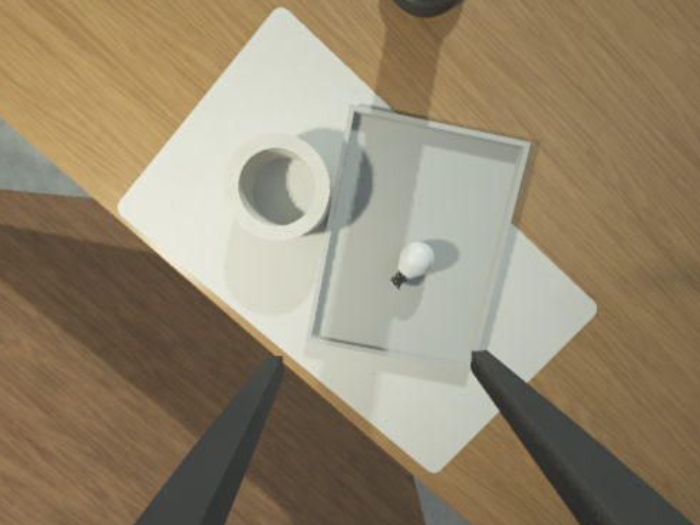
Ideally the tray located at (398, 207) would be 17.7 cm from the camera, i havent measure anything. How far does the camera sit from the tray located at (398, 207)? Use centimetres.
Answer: 35.5 cm
